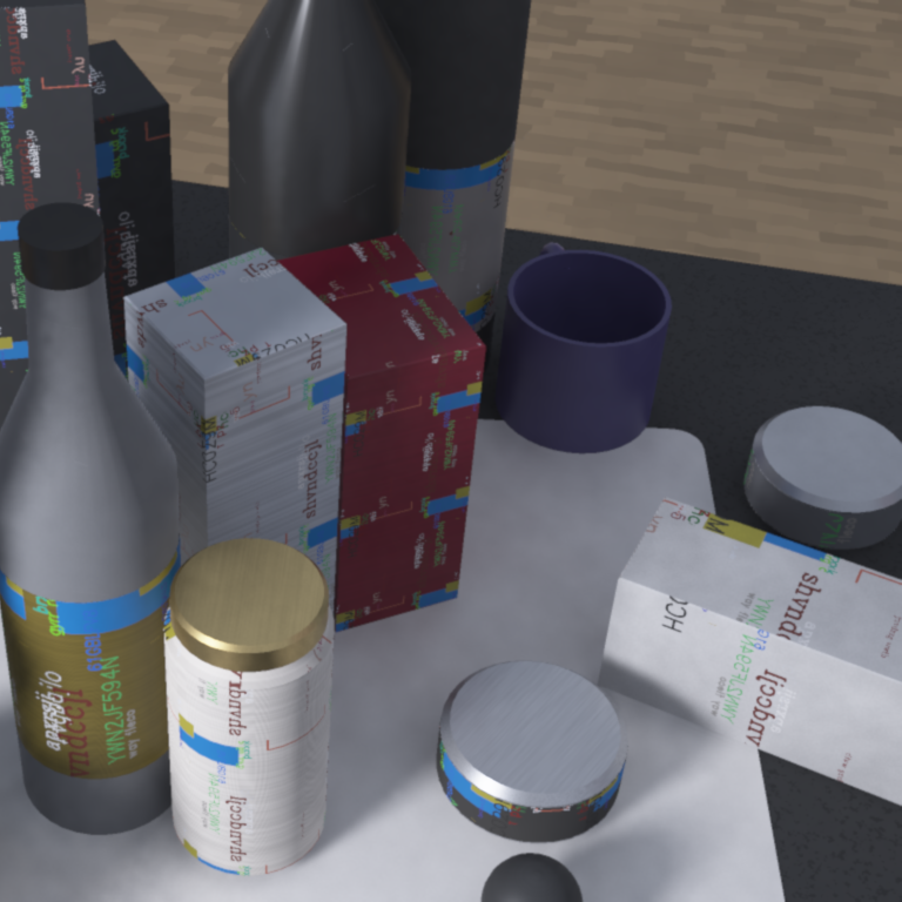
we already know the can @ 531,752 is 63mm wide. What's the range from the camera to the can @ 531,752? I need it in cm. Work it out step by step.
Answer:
True size ≈ 6.3 cm, as given
Edges: (440, 734), (623, 770)
Size in pixels = √((623 − 440)² + (770 − 734)²) = 187 px
Focal length ≈ 1760 px
Depth = focal length × true size ÷ size in pixels = 1760 × 6.3 ÷ 187 = 59.3 cm
